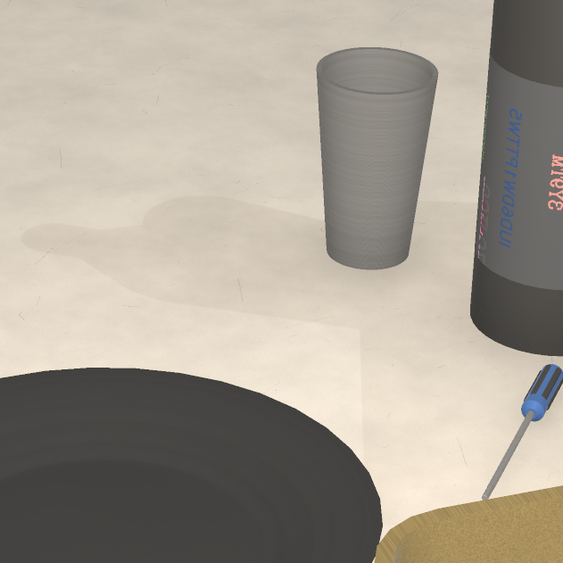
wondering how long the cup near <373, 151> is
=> About 4.9 inches.
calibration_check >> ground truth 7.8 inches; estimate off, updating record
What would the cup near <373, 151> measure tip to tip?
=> It's 7.8 inches long.
